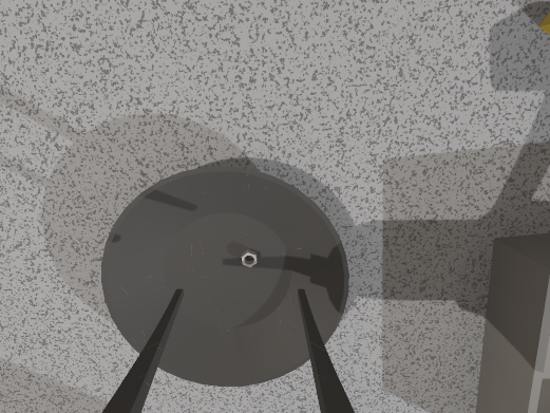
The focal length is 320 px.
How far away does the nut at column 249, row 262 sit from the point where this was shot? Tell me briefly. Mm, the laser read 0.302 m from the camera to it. You said it's 0.302 m.
